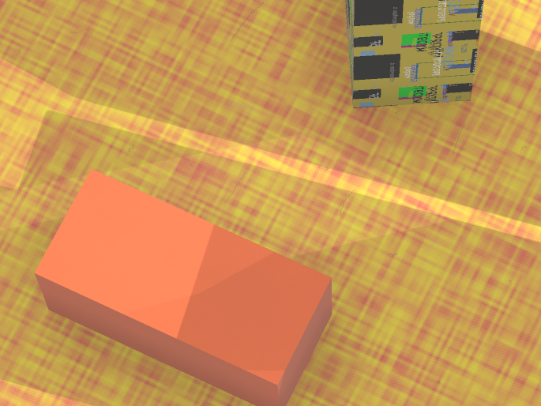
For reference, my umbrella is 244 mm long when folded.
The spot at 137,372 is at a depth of 1134 mm.
